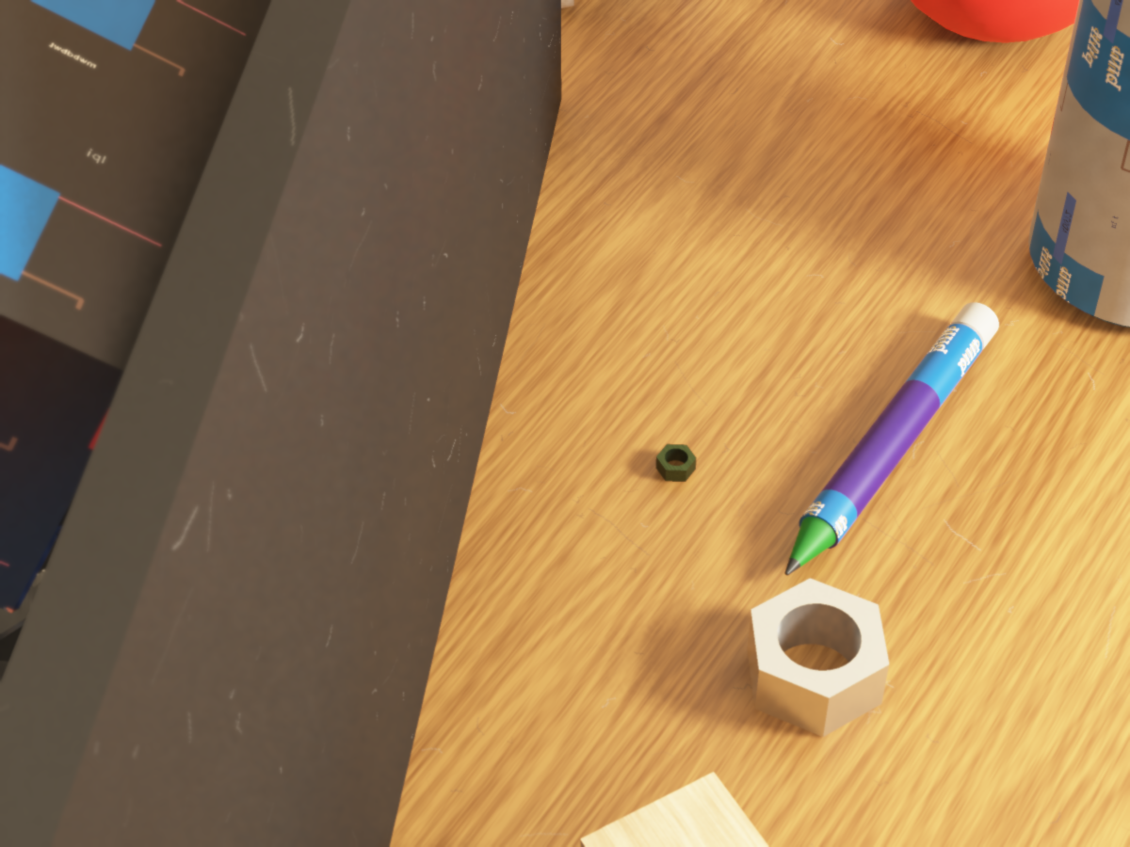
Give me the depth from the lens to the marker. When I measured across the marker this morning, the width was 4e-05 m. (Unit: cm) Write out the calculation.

4e-05 m can't be right, so I'll go by the picture.
Actual size ≈ 1.2 cm
Edges: (870, 428), (904, 454)
Size in the image = √((904 - 870)² + (454 - 428)²) = 43 px
Focal length ≈ 2120 px
Depth = focal length · actual size / size in the image = 2120 · 1.2 / 43 = 59.2 cm
